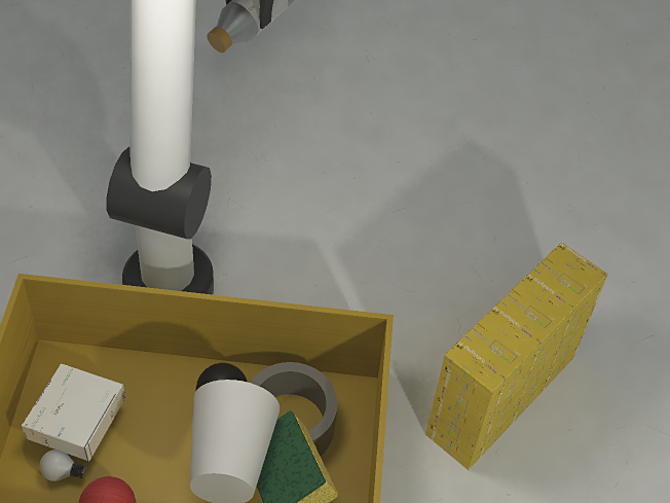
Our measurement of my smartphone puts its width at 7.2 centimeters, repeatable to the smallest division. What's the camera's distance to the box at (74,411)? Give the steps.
Real span ≈ 8.0 cm
Opposite edges: (42, 393), (105, 429)
Span in the image = sqrt((105 - 42)^2 + (429 - 393)^2) = 73 px
Focal length ≈ 1110 px
Distance from the camera = focal length * real span / span in the image = 1110 * 8.0 / 73 = 121.6 cm
